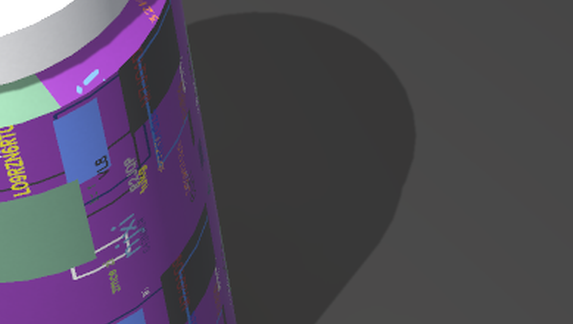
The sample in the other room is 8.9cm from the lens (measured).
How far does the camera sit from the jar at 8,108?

The depth is 39.8cm.

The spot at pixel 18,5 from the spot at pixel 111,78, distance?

About 2.4cm, straight-line.

